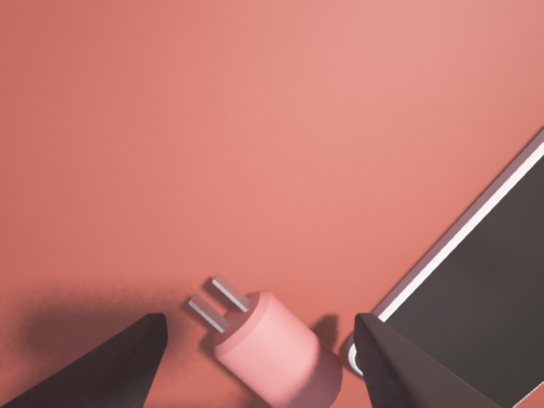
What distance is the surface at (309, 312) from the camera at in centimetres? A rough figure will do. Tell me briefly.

Around 13cm.

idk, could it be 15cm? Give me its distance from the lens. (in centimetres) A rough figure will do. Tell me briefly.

Maybe 13cm.

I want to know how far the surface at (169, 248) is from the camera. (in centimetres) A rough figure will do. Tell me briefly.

The camera is 12cm from the surface at (169, 248).

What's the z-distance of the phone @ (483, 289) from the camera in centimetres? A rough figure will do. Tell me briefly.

It's 12cm away.

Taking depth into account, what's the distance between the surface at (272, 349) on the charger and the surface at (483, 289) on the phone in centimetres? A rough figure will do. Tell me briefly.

8cm or so.

